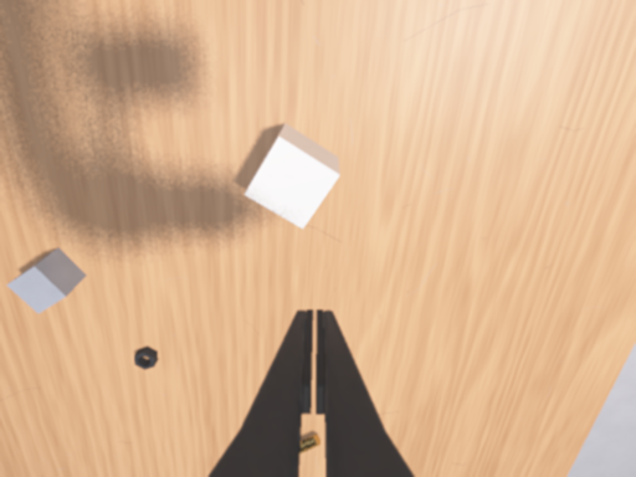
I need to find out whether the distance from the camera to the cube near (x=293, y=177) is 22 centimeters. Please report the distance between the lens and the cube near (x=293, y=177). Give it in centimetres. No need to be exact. I'd say 24 centimeters.
